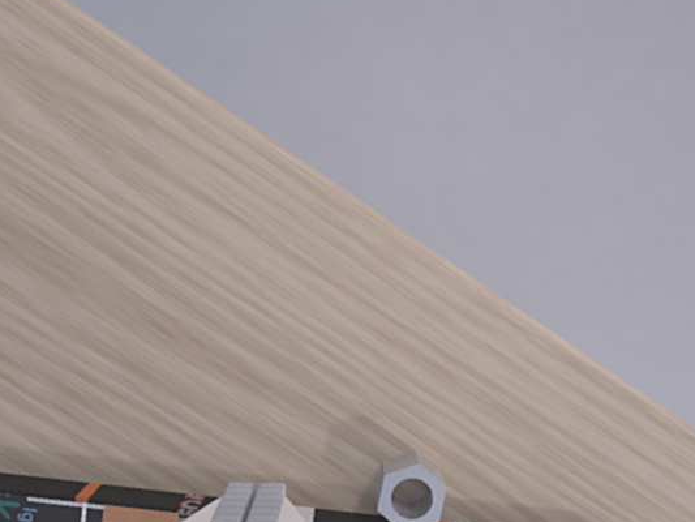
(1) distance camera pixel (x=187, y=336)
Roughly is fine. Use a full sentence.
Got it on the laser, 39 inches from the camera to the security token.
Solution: The range from the camera to pixel (x=187, y=336) is 7 inches.
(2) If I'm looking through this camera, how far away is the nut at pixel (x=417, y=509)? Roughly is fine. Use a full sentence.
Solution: In camera coordinates, the nut at pixel (x=417, y=509) has a depth of 7 inches.
